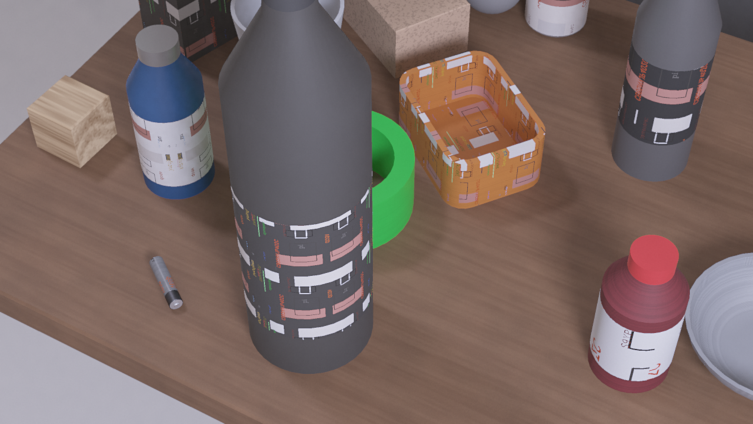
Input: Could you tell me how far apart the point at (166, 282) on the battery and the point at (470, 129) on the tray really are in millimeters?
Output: 278 mm
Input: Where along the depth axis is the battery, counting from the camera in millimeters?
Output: 939 mm
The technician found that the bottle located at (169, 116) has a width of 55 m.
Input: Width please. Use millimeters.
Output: It looks closer to 55 mm, so I'd double-check that 55 m.
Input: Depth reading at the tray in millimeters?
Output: 1051 mm
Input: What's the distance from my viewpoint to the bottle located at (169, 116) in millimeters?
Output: 941 mm
